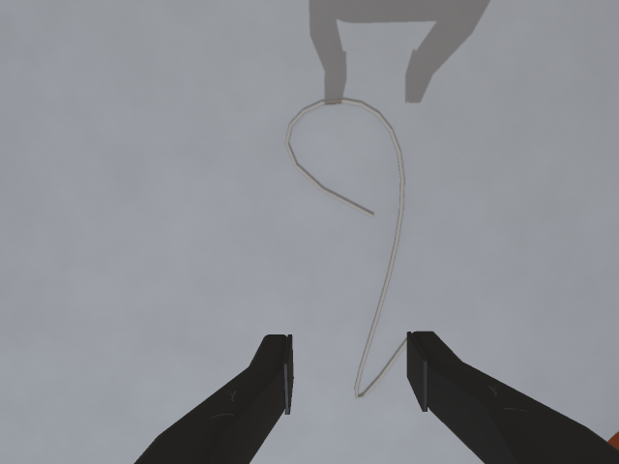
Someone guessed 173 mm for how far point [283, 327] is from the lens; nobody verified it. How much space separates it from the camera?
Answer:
About 345 mm
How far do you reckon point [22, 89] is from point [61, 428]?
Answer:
About 275 mm
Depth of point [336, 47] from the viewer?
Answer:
About 310 mm
